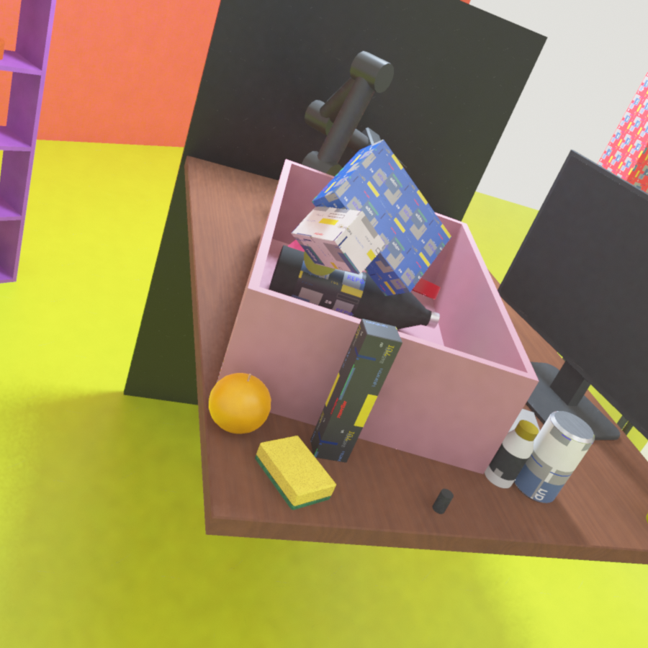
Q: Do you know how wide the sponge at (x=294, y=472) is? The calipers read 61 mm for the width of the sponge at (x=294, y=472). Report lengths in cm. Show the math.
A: True size = 6.1 cm, as given
No estimate is needed, so the answer is 6.1 cm.
